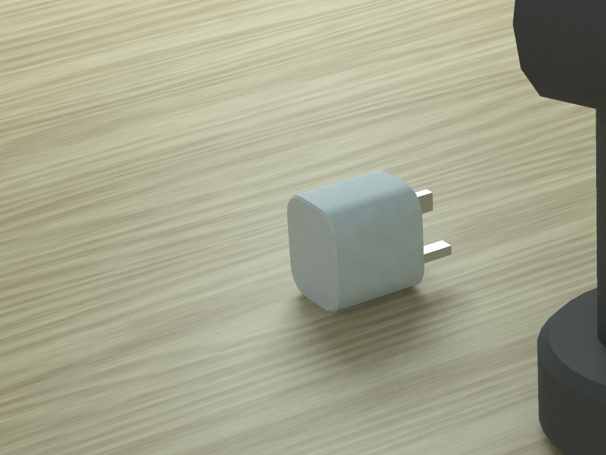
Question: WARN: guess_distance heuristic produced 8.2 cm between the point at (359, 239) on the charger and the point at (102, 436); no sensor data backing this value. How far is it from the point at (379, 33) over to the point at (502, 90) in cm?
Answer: 10.7

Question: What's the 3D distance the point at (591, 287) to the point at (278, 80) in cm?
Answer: 28

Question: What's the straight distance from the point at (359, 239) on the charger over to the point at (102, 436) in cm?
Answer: 13.3

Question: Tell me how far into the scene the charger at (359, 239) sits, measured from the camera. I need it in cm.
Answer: 88

